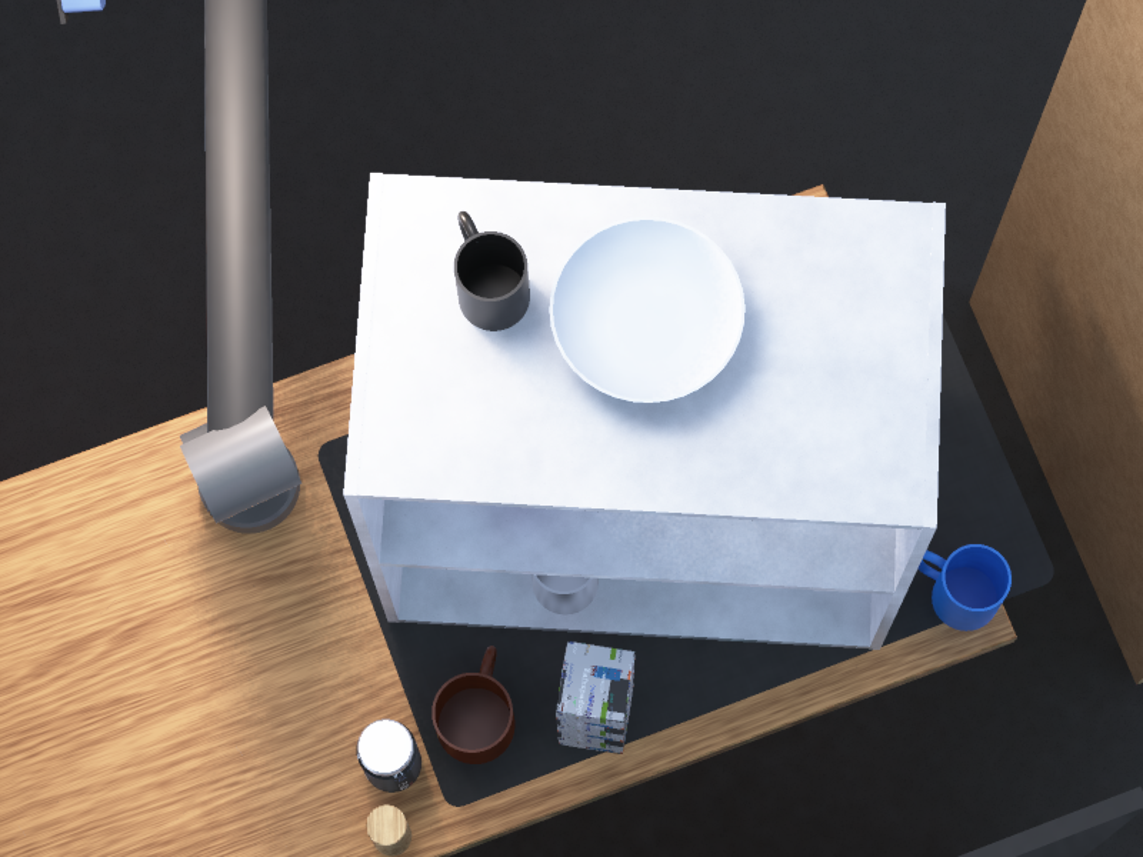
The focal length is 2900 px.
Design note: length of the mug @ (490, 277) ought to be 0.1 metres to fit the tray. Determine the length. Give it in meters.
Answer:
approx. 0.09 metres
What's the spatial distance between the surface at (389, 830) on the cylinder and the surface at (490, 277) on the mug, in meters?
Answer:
approx. 0.65 metres
